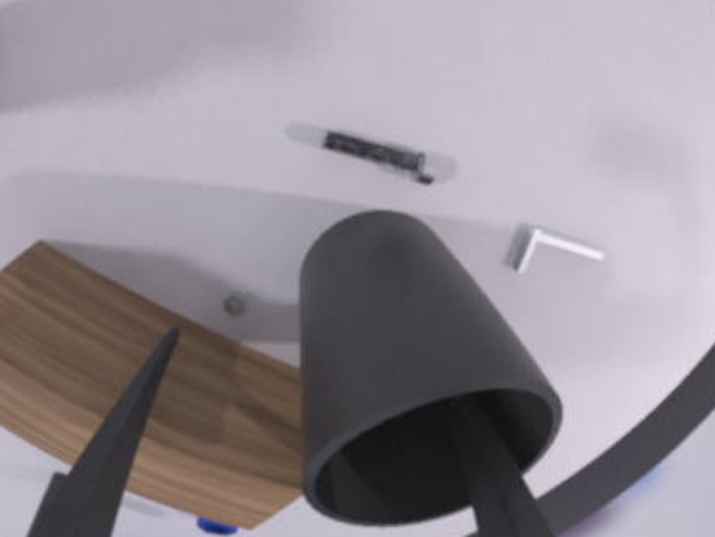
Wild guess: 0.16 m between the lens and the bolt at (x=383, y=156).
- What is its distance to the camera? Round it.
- 0.13 m
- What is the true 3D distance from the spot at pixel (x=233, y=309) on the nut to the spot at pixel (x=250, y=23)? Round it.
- 0.12 m
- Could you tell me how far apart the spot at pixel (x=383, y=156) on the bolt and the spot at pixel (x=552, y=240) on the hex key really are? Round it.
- 0.1 m
